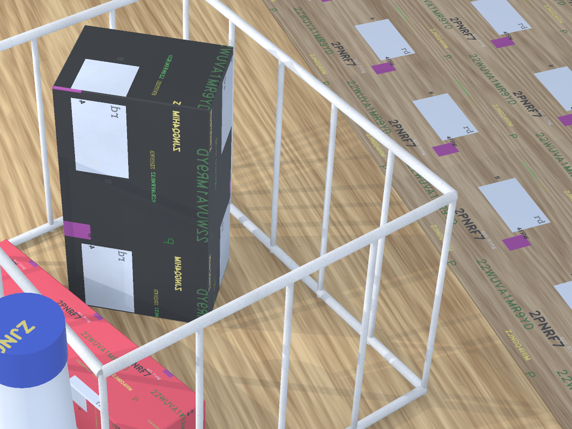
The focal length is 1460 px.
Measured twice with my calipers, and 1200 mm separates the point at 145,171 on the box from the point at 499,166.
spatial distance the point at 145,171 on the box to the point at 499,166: 1200 mm
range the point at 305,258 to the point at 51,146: 190 mm
